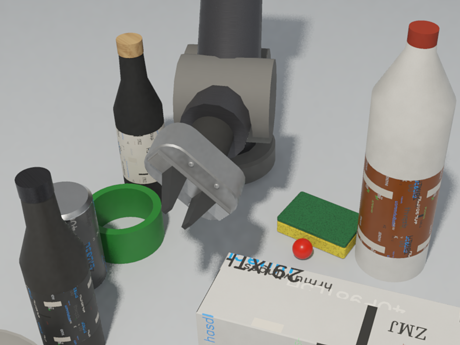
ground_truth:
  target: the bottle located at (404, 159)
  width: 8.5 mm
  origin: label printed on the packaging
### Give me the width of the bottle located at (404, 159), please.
8.5 mm can't be right. It looks like about 8.5 cm.

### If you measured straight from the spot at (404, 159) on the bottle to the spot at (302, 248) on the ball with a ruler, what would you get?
19.2 cm

